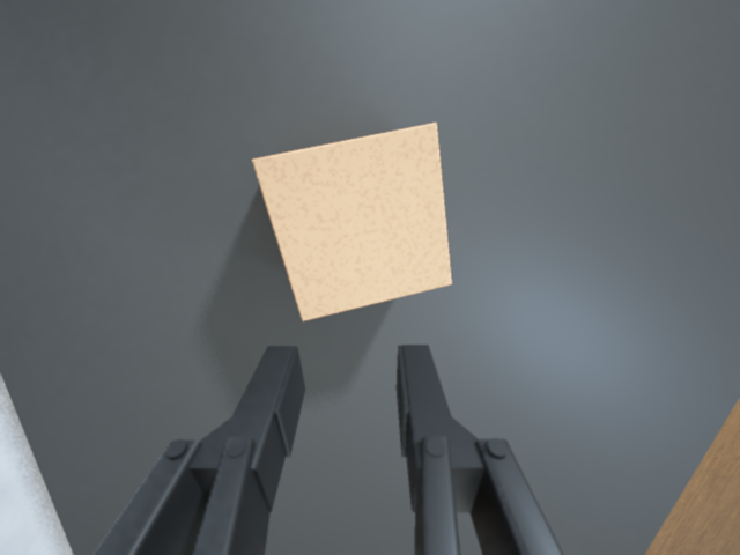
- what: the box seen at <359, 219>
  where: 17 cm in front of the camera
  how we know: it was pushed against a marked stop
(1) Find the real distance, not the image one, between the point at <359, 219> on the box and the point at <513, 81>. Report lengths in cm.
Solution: 16.5
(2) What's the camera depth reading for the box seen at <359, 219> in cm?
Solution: 17
